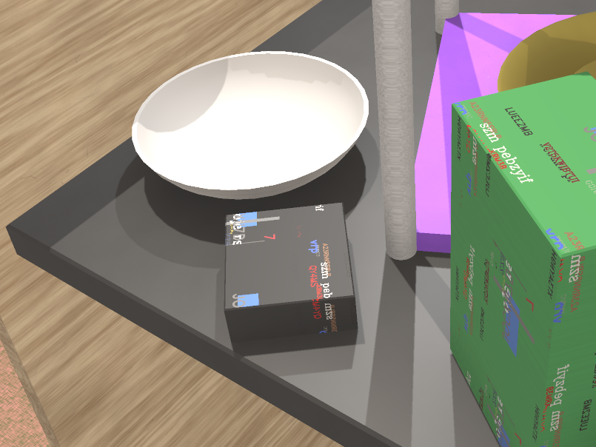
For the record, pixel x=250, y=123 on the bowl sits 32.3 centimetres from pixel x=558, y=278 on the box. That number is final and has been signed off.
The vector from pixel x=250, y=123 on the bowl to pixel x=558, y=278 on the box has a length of 32.3 centimetres.
